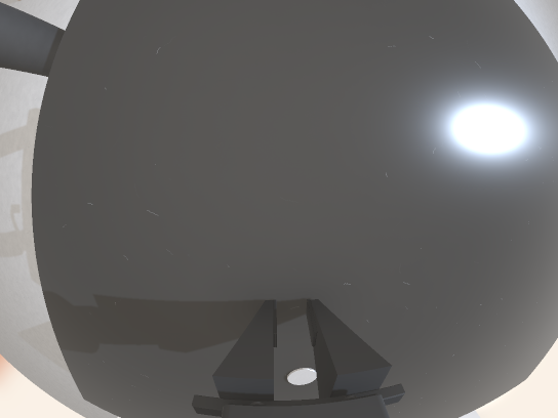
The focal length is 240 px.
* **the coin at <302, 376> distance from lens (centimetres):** 15.7
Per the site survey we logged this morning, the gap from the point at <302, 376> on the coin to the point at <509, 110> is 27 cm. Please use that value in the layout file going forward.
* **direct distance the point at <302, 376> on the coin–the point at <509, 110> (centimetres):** 27
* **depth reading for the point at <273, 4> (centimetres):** 9.1
